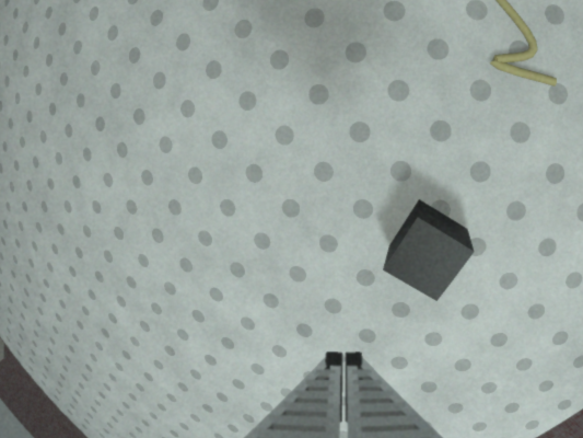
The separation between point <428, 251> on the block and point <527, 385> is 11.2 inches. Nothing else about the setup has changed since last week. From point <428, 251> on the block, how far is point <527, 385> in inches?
11.2 inches
